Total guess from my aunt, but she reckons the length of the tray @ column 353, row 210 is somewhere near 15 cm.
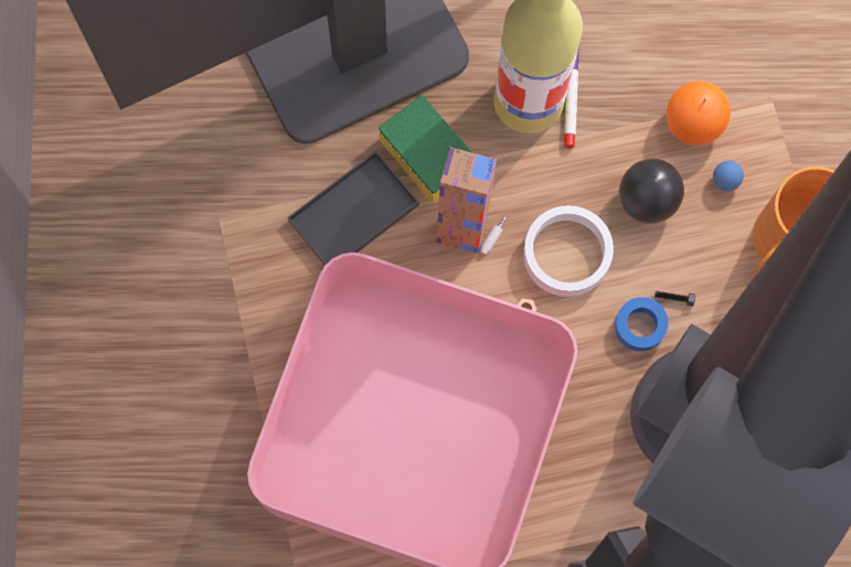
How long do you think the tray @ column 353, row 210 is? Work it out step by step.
Depth ≈ 160.0 cm
Endpoints: (308, 245), (398, 177)
Size in pixels = sqrt((398 - 308)^2 + (245 - 177)^2) = 113 px
Focal length ≈ 1500 px
Real size = depth * size in pixels / focal length = 160.0 * 113 / 1500 = 12.1 cm
